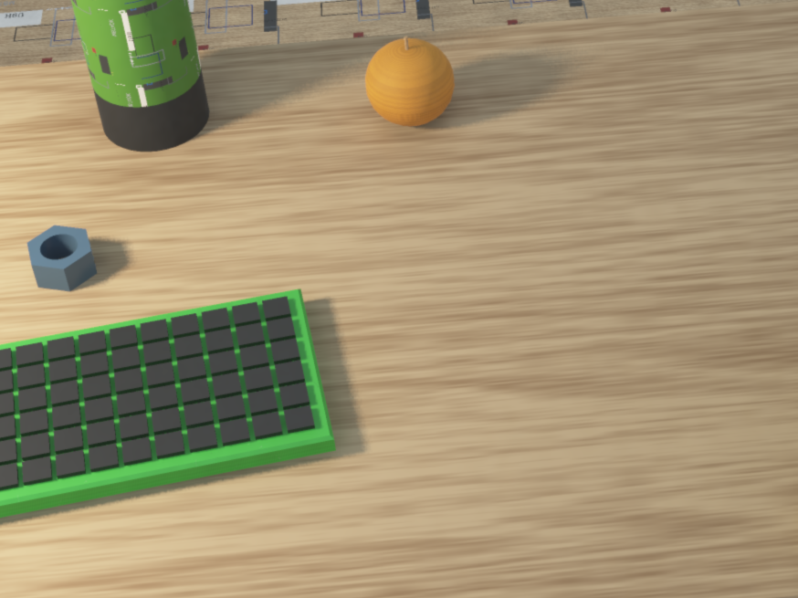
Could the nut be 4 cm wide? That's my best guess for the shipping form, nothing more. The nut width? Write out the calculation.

Depth ≈ 115.1 cm
Edges: (31, 265), (91, 250)
Apparent size = √((91 − 31)² + (265 − 250)²) = 62 px
Focal length ≈ 1800 px
Physical size = depth × apparent size ÷ focal length = 115.1 × 62 ÷ 1800 = 4.0 cm
